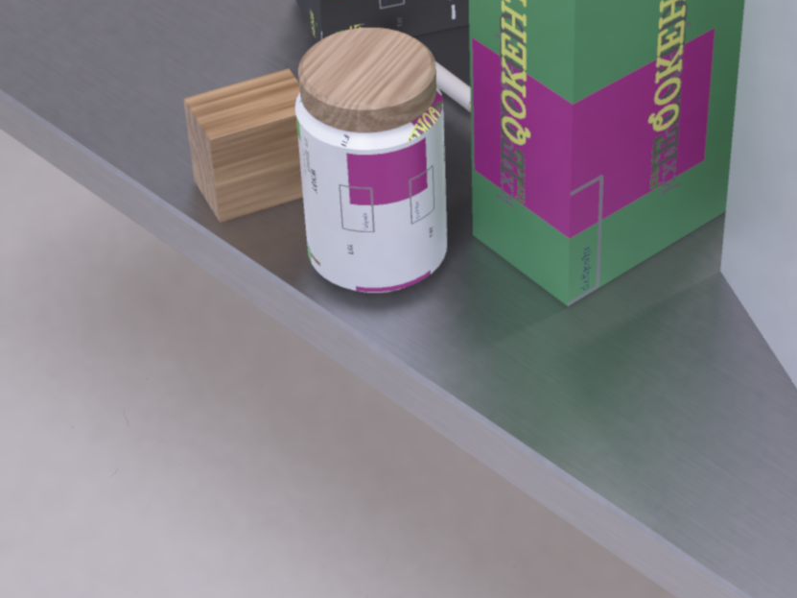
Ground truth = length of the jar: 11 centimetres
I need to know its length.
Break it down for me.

True span ~ 11.0 cm (your figure)
No estimate is needed, so the answer is 11.0 cm.
